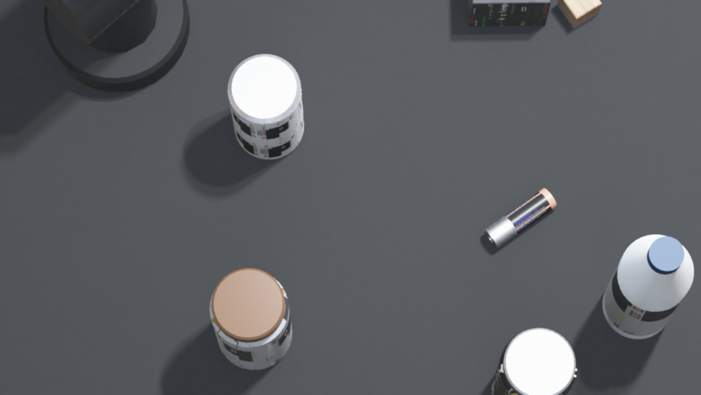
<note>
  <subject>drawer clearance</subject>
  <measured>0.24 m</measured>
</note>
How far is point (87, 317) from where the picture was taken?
2.01 m
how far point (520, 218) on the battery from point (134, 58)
0.39 m
